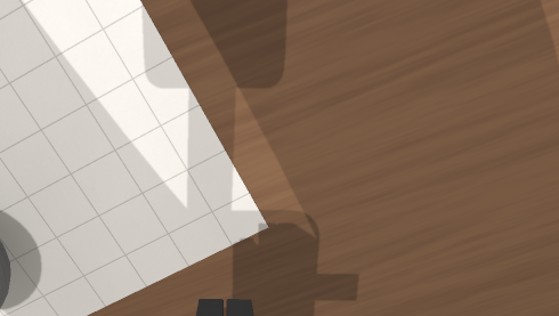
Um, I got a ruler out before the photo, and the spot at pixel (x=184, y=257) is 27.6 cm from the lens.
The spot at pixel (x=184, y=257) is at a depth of 27.6 cm.
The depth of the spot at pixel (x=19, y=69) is 24 cm.
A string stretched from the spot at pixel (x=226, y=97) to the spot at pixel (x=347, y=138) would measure 5.6 cm.
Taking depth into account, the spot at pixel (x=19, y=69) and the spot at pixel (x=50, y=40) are 1.8 cm apart.
